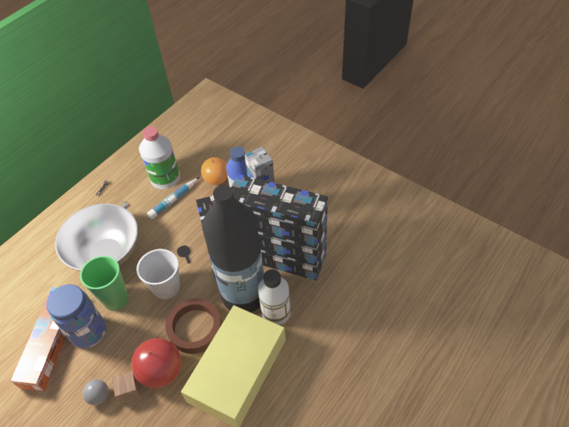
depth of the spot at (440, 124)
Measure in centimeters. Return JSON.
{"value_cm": 219}
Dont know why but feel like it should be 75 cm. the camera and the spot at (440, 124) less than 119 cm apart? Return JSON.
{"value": false}
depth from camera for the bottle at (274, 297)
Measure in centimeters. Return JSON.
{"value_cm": 97}
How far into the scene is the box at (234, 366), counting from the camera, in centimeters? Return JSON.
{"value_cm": 95}
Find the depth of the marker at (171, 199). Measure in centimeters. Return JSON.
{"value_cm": 122}
